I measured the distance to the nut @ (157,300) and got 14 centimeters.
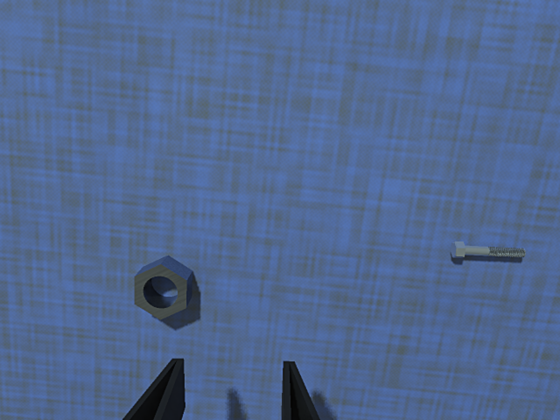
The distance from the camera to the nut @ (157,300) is 14 centimeters.
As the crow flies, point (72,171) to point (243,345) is 8 centimeters.
